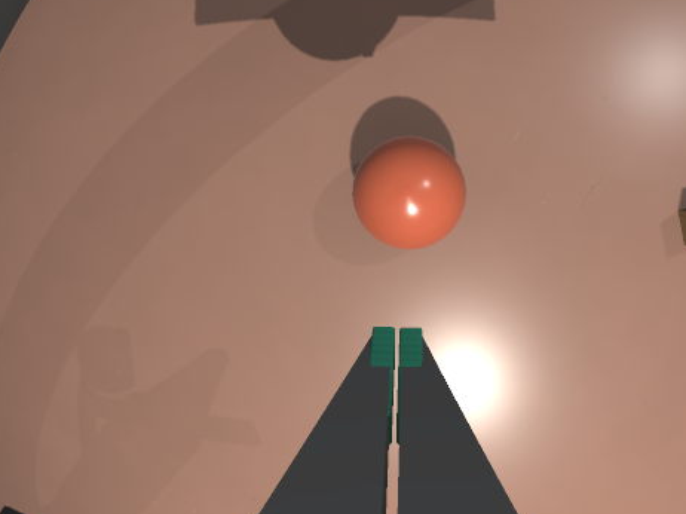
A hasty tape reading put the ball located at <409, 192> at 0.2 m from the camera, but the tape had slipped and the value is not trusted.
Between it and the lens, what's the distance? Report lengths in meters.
0.21

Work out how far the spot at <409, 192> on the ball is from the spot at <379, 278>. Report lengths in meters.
0.08

